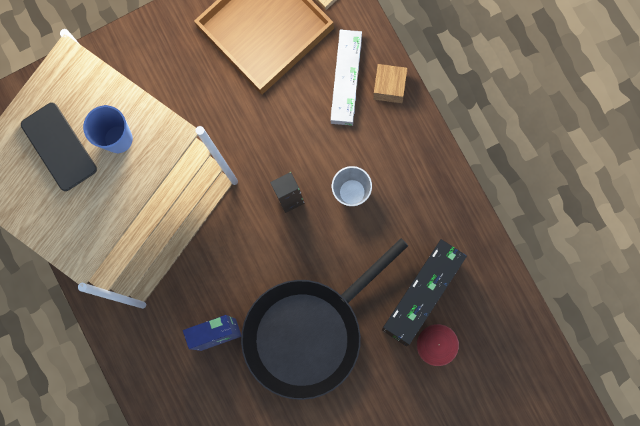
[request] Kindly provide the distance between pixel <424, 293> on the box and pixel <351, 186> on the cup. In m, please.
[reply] 0.31
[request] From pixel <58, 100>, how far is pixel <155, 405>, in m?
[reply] 0.74
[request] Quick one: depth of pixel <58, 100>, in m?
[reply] 1.92
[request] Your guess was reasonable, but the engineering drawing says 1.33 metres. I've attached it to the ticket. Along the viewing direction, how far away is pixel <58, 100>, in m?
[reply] 1.33
